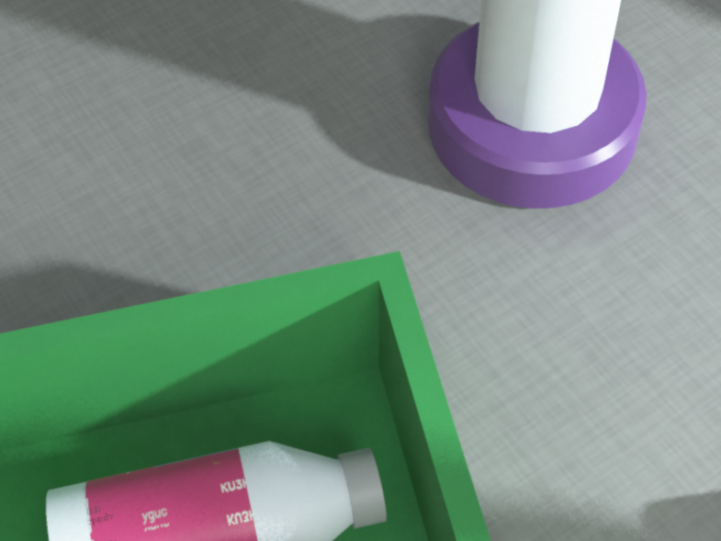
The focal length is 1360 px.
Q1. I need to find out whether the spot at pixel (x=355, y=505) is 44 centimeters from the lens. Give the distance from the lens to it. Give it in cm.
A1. 53.4

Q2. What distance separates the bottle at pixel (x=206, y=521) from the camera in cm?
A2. 51.6

